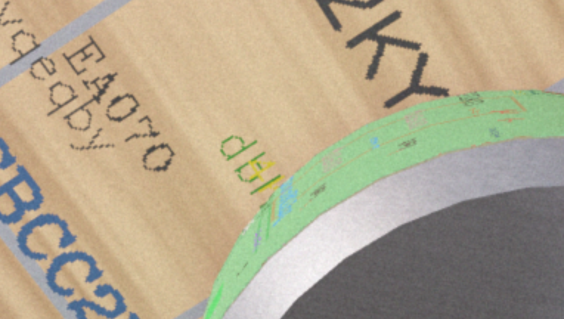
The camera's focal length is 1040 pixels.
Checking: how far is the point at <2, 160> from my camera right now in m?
0.14 m
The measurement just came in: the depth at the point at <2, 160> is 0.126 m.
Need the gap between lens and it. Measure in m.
0.126 m
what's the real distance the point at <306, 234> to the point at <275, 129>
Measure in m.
0.029 m
